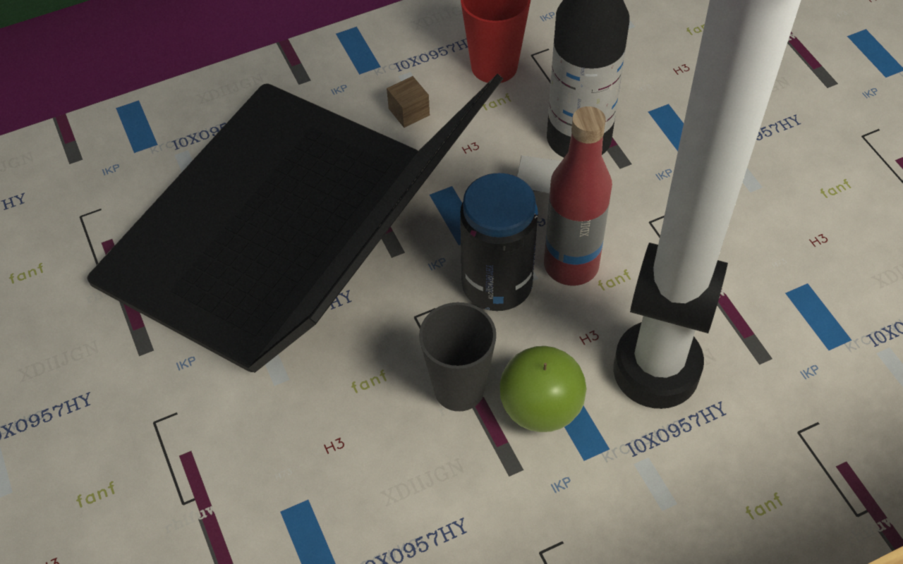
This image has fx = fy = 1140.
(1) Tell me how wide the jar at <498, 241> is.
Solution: 7.3 cm
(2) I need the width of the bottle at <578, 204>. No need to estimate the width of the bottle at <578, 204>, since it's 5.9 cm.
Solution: 5.9 cm
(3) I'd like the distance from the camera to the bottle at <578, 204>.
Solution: 110.3 cm
